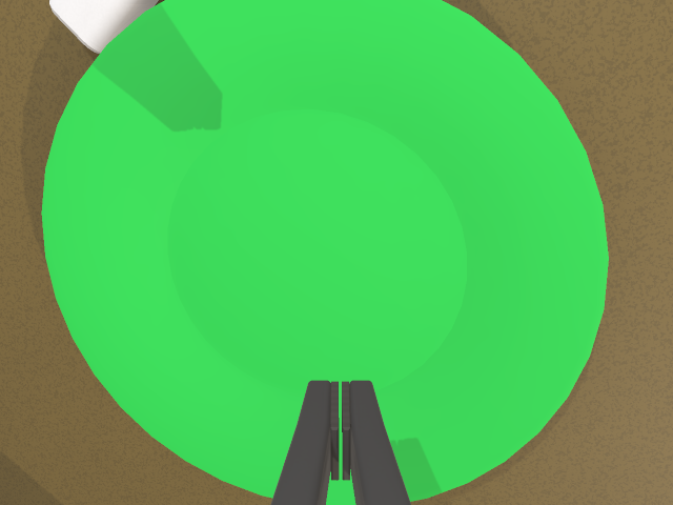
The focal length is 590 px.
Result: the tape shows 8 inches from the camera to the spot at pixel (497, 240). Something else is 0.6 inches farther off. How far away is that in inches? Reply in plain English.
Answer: It works out to 8.6 inches.
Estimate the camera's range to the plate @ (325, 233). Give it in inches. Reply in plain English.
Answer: It's 8.6 inches away.
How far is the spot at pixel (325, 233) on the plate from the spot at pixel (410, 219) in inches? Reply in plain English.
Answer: 1.3 inches
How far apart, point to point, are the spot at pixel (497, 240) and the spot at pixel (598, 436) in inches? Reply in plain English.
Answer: Straight line: 3.7 inches.
